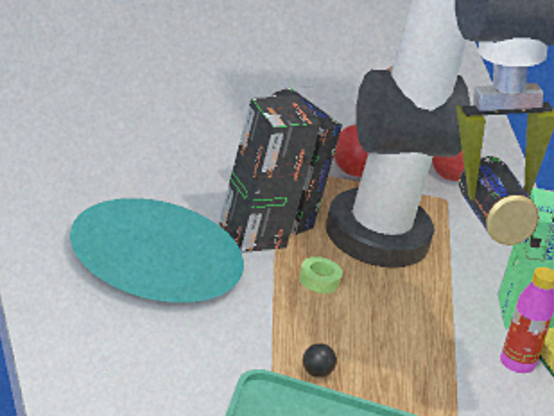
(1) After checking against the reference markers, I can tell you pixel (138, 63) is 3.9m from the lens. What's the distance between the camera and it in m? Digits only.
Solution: 3.9
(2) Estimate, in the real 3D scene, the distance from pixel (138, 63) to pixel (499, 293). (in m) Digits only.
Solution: 0.5
